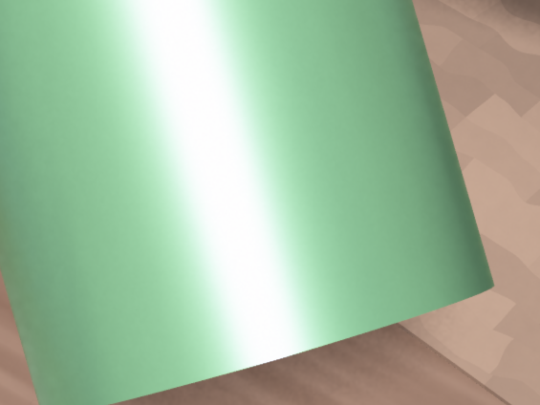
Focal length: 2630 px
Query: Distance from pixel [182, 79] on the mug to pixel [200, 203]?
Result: Around 0.018 m
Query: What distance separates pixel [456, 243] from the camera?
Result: Around 0.386 m
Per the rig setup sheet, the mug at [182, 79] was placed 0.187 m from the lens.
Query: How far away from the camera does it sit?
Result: 0.187 m
